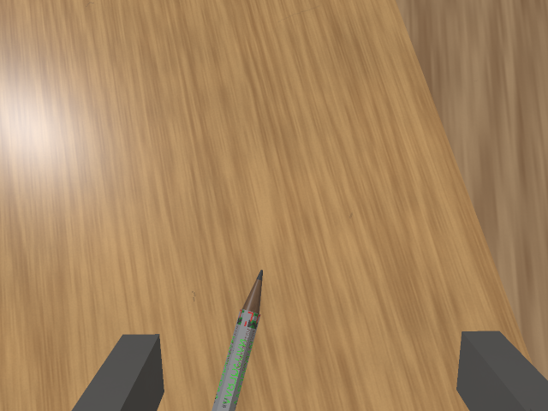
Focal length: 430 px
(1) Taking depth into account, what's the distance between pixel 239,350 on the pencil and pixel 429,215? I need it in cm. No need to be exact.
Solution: I get 11 centimeters.
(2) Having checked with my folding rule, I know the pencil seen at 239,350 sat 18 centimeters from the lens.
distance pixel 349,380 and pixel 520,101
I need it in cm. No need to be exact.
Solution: I get 16 centimeters.
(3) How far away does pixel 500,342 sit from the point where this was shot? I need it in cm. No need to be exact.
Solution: It's 14 centimeters away.
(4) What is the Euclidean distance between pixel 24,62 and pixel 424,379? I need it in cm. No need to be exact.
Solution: I get 25 centimeters.
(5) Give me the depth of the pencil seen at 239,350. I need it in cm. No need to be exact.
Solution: 18 centimeters from the camera.
